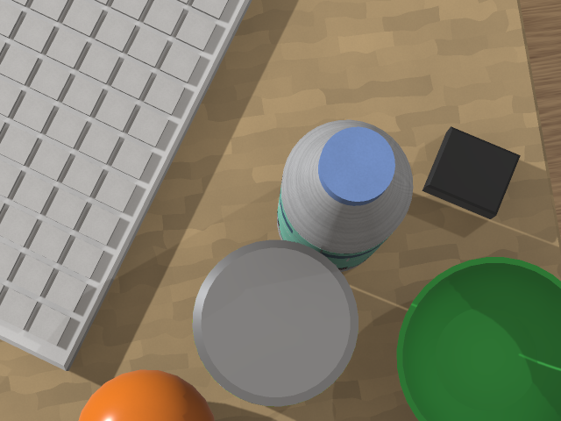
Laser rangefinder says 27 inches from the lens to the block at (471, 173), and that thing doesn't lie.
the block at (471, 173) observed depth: 27 inches
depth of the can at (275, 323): 23 inches
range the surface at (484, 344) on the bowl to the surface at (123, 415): 7.7 inches
